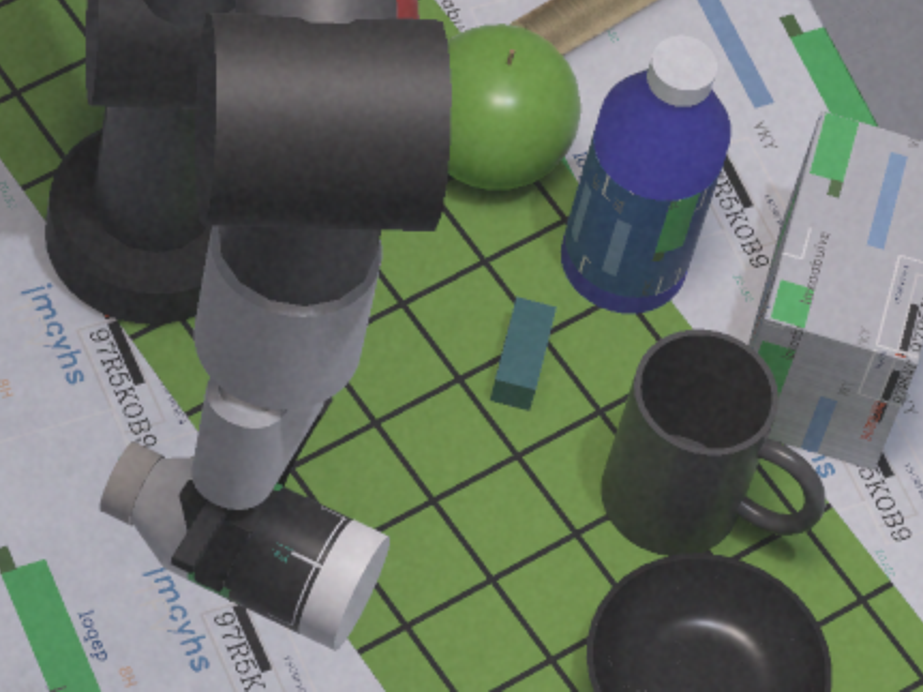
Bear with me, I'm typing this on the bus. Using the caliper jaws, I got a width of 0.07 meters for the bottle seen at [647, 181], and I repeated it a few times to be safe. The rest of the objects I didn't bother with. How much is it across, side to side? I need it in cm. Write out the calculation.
Real size = 7.0 cm (from the question)
No estimate is needed, so the answer is 7.0 cm.
